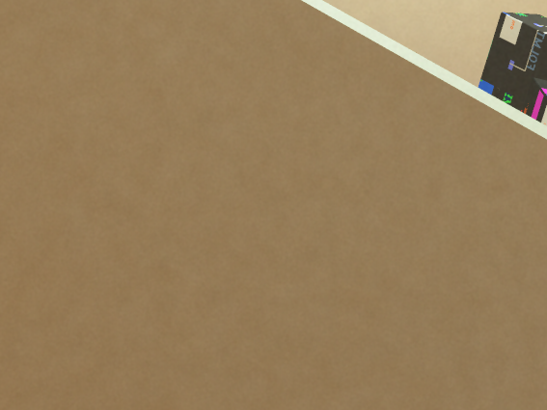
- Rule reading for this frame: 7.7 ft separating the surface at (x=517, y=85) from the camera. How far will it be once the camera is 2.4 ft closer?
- Going by the figure you gave, it's 5.3 ft.
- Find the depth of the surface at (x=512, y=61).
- The surface at (x=512, y=61) sits 7.7 ft from the camera.
